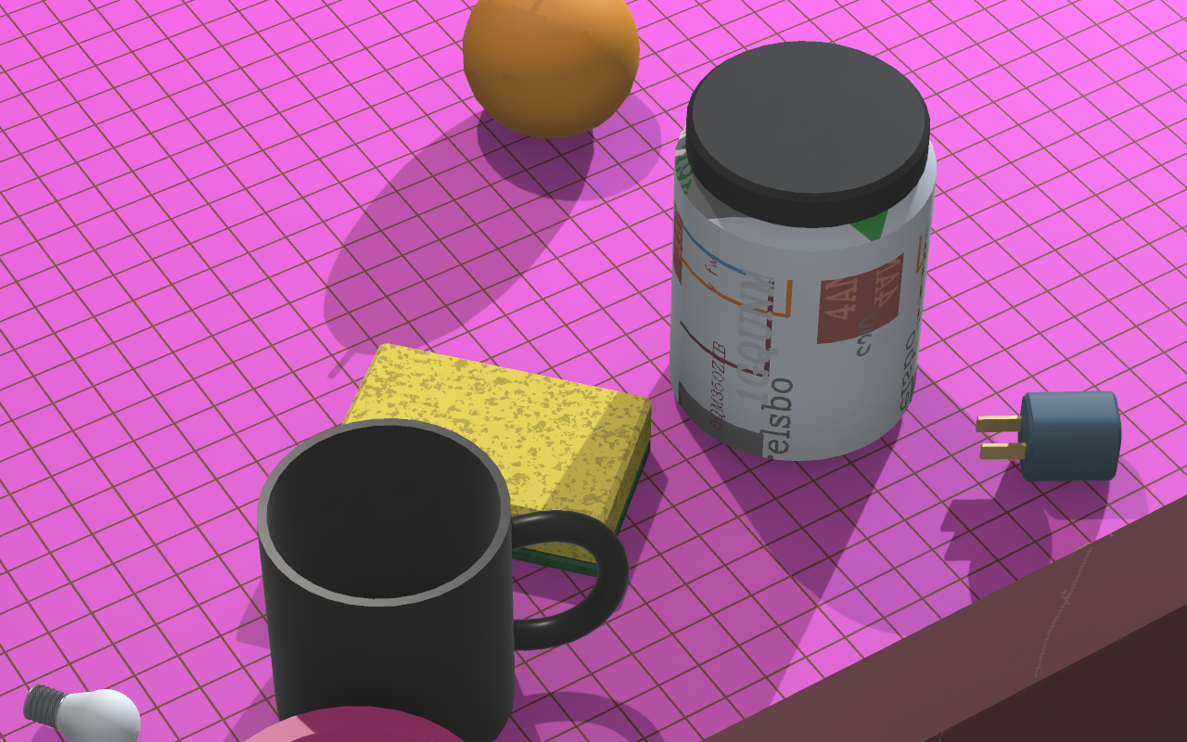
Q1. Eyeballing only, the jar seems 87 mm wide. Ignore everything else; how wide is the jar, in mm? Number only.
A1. 84

